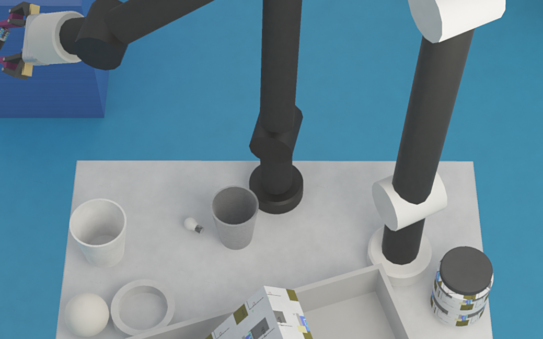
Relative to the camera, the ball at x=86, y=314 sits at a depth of 1.75 m.
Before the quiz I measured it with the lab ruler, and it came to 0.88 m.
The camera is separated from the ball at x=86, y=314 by 0.88 m.
